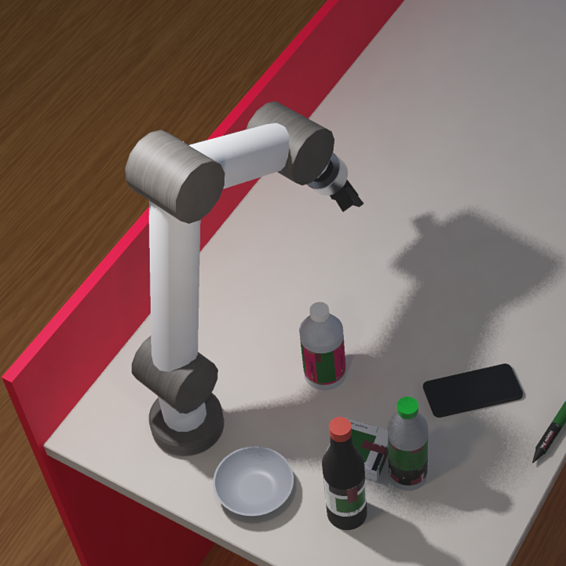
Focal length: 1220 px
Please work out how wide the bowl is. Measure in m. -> 0.12 meters
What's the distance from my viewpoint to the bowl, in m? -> 1.9 meters
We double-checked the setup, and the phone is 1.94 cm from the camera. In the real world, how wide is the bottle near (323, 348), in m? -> 0.07 meters
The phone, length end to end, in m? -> 0.14 meters
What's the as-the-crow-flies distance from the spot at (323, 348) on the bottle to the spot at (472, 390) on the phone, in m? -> 0.25 meters
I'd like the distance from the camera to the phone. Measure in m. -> About 1.94 meters, going by the photo. Is 1.94 cm a typo?
